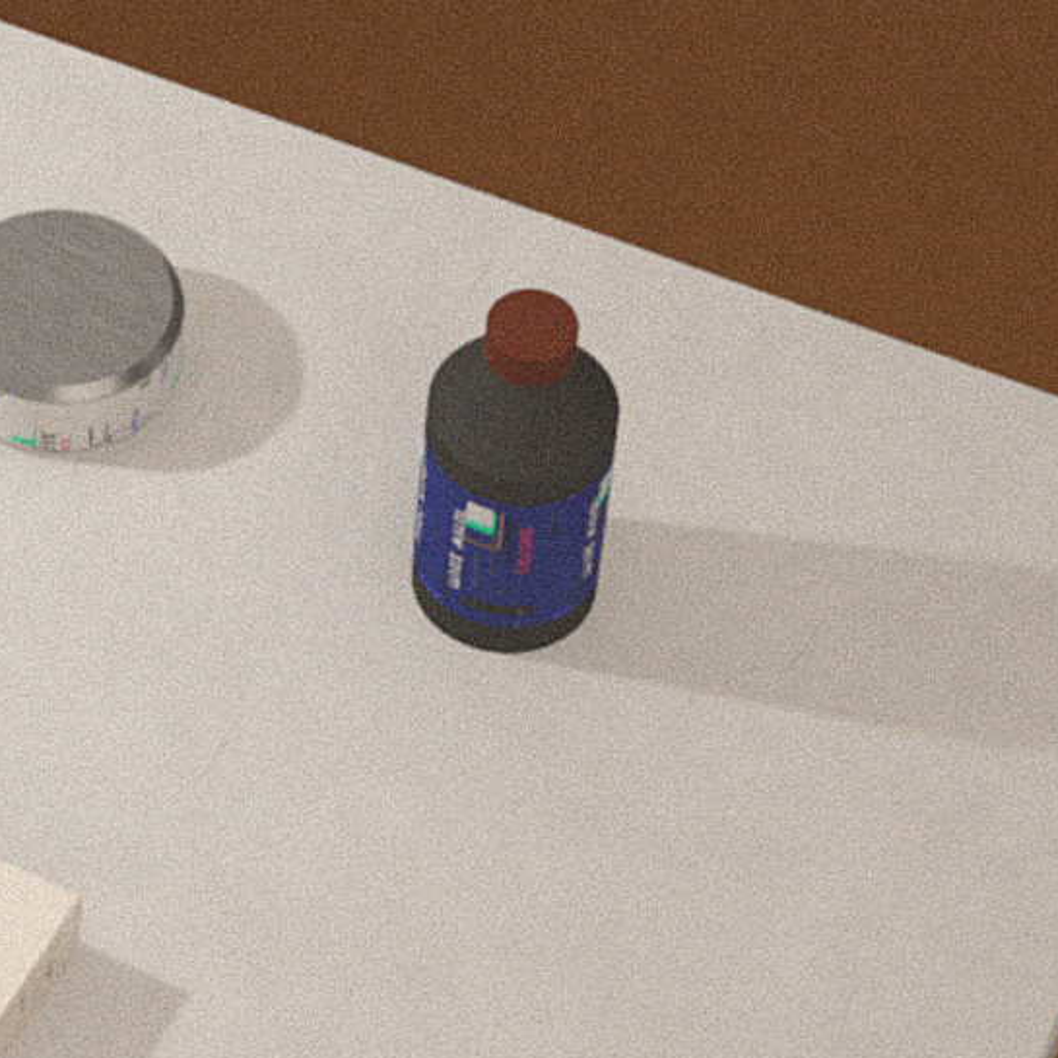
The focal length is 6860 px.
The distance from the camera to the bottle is 221 centimetres.
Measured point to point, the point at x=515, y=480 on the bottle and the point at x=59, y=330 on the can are 19 centimetres apart.
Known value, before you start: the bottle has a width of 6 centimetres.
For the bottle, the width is 6 centimetres.
